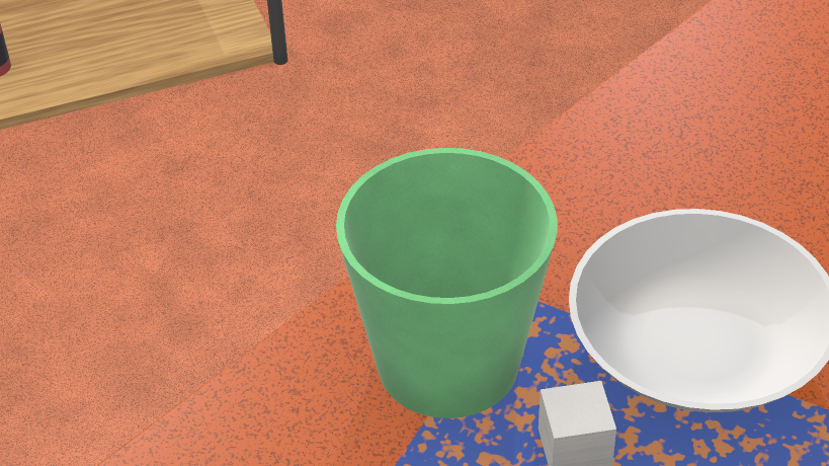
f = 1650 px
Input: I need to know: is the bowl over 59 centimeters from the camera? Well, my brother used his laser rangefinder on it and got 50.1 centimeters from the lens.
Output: No
